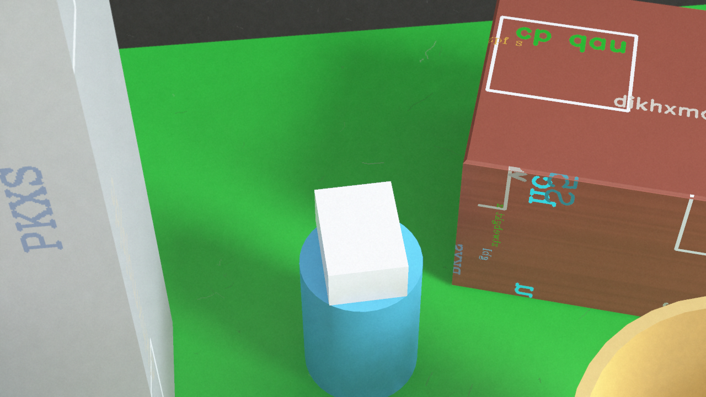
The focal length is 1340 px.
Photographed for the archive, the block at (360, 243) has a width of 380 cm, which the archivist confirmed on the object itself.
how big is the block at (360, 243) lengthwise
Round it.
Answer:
3 cm
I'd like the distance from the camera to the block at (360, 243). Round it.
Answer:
33 cm
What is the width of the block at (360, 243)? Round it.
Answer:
380 cm can't be right. It looks like about 2 cm.
